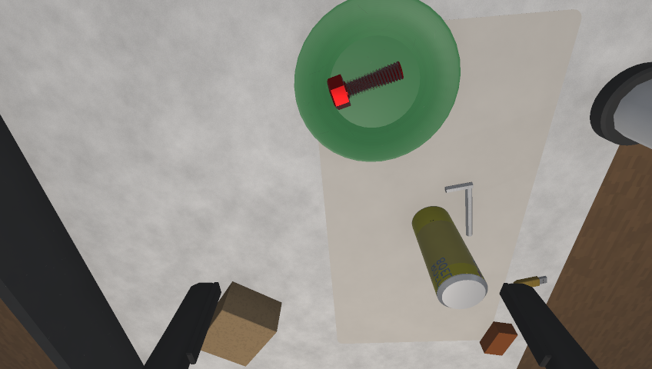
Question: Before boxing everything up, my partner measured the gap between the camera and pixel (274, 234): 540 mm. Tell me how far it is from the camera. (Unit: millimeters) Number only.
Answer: 540

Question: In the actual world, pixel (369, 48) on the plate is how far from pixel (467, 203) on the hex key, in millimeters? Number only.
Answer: 279

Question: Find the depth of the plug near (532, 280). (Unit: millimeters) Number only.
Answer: 569

